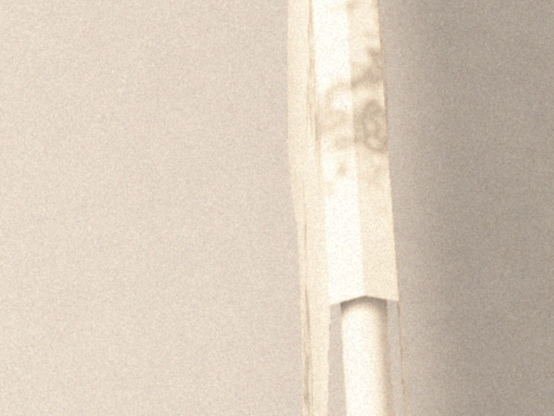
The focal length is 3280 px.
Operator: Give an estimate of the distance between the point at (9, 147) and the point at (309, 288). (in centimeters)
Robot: approximately 24 cm
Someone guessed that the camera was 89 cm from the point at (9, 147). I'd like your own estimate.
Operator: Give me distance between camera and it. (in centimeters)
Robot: approximately 94 cm
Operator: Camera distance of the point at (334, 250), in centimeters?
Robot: approximately 61 cm
